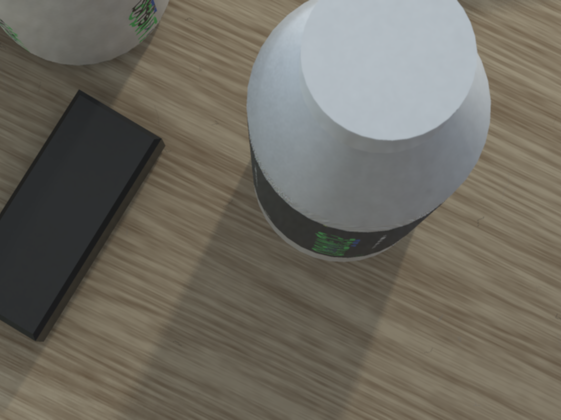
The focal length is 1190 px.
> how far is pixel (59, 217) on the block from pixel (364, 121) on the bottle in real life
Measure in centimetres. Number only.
14.1
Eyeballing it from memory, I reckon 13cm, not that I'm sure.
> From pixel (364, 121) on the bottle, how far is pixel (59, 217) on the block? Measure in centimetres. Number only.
14.1
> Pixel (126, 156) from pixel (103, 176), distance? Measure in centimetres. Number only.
0.8
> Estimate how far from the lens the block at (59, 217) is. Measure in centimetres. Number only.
32
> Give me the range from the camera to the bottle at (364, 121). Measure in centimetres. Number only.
20.1
